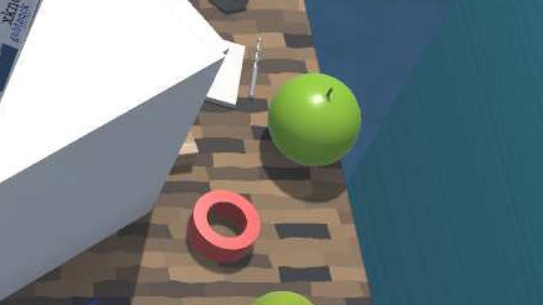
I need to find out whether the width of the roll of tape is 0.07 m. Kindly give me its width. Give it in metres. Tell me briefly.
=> The roll of tape has a width of 0.05 m.
